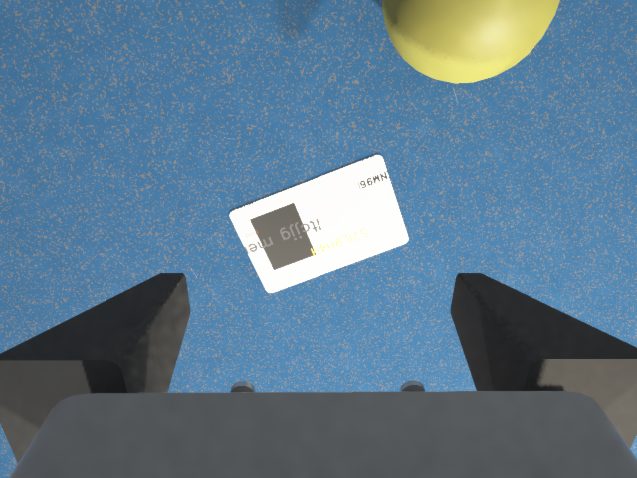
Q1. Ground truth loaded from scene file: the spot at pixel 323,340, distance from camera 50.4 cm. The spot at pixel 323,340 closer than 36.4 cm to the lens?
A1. no

